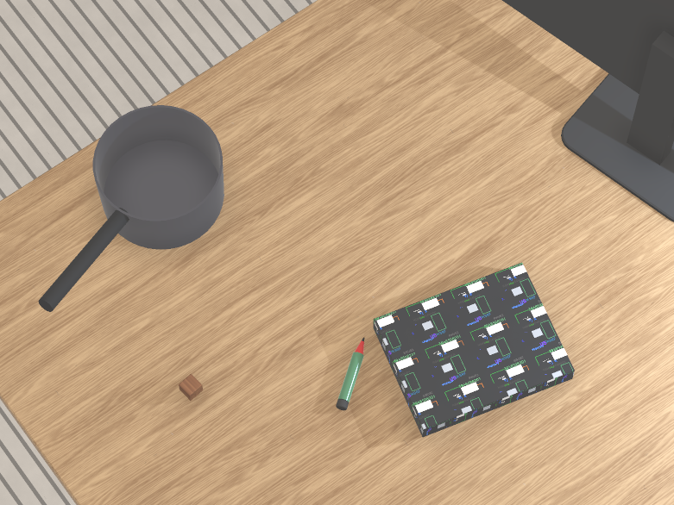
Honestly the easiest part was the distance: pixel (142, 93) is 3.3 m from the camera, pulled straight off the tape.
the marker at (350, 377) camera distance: 2.39 m
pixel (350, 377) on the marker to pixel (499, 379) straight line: 0.16 m
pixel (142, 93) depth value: 3.3 m
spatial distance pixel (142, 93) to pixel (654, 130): 1.08 m
